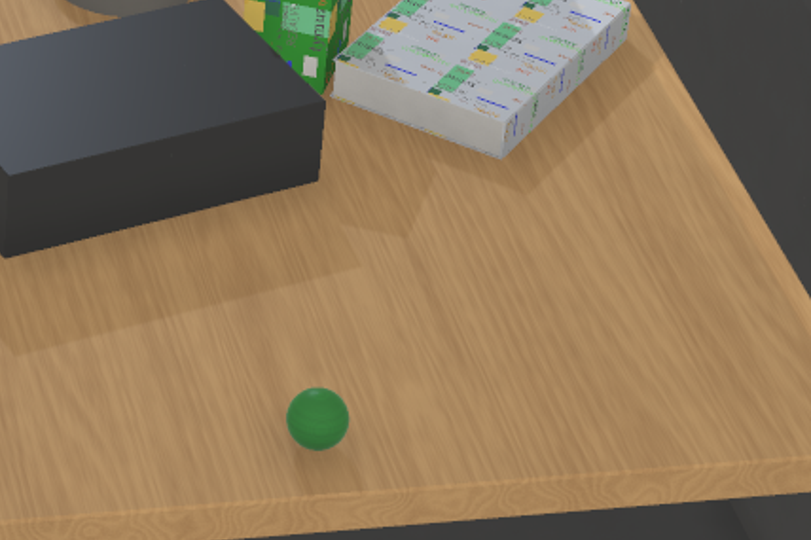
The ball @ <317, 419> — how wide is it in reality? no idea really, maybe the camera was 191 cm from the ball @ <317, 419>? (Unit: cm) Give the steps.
Depth ≈ 249.0 cm
Edge pixels: (287, 418), (347, 418)
Apparent size = 347 − 287 = 60 px
Focal length ≈ 3980 px
Physical size = depth × apparent size ÷ focal length = 249.0 × 60 ÷ 3980 = 3.8 cm
